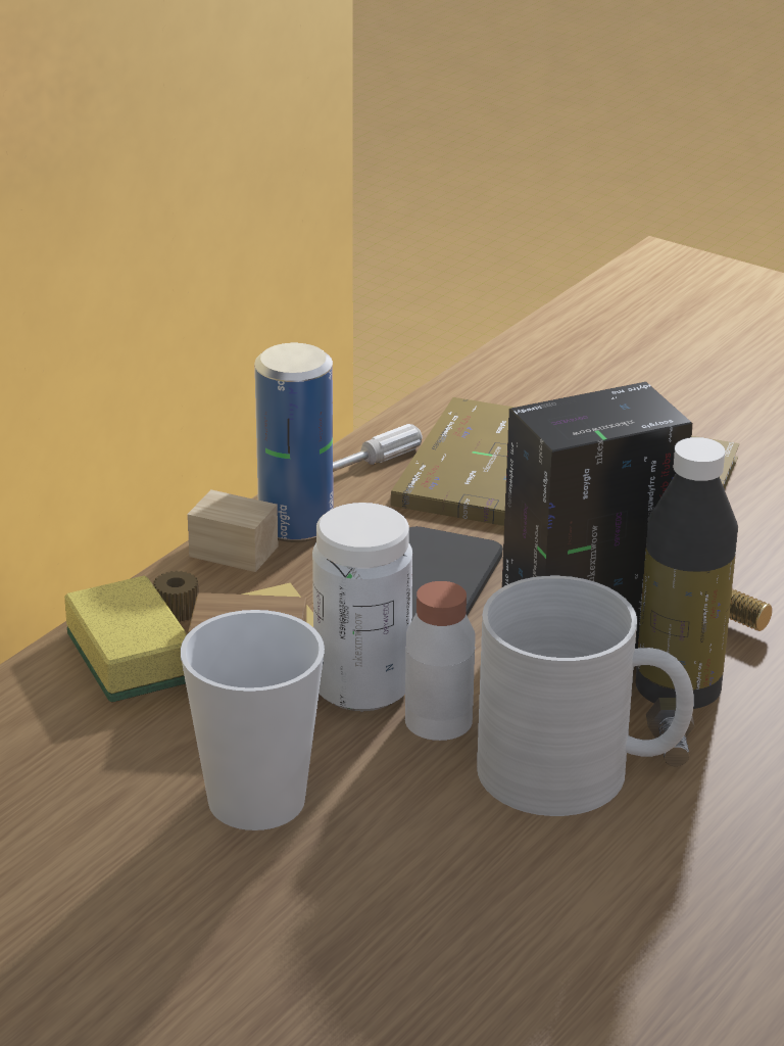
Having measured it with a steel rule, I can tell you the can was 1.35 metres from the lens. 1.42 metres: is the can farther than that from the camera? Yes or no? no
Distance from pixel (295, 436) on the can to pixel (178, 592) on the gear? 0.12 metres
